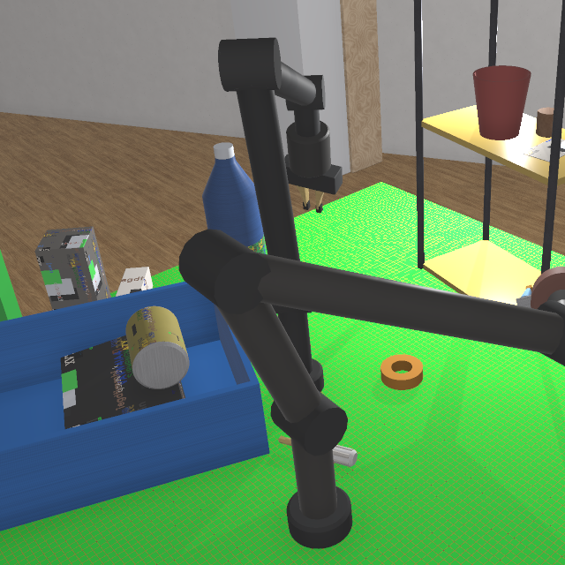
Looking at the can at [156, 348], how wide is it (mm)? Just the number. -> 72
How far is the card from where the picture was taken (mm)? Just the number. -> 1181
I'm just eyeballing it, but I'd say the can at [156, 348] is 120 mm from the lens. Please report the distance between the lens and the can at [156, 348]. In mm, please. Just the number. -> 1024
